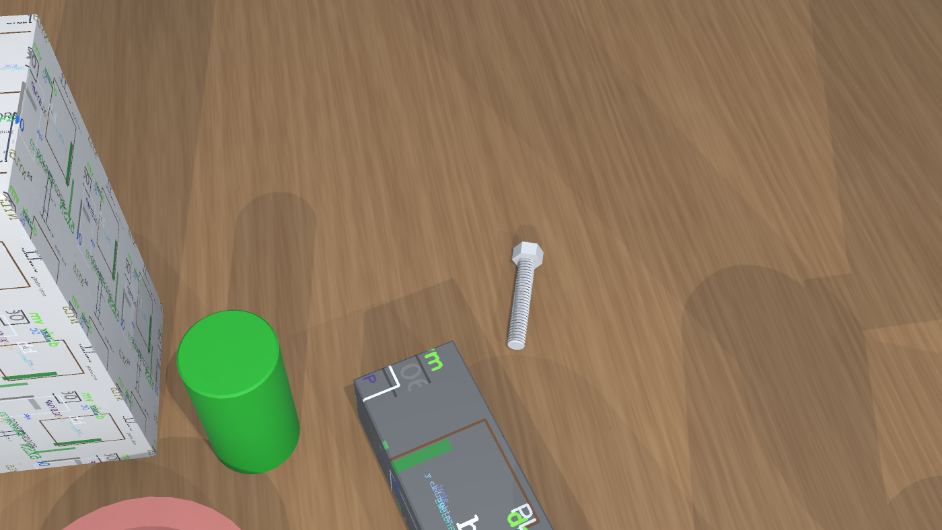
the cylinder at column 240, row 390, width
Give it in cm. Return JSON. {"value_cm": 3.5}
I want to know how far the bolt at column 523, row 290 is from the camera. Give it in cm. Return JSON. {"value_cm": 44.5}
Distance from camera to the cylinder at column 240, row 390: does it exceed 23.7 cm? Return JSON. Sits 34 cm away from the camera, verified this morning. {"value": true}
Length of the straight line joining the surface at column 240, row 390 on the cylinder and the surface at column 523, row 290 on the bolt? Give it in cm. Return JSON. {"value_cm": 15}
